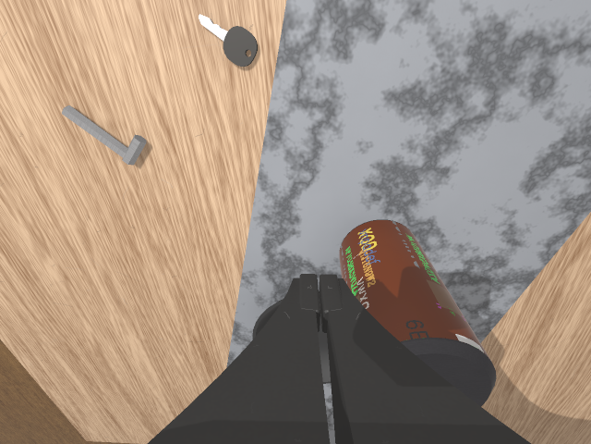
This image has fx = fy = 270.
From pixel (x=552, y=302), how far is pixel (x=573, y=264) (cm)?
4 centimeters
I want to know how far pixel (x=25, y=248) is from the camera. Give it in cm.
27 centimeters
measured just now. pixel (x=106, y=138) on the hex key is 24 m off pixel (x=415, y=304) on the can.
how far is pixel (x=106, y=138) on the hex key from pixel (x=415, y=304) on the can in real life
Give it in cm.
24 m can't be right. It looks like about 24 centimeters.
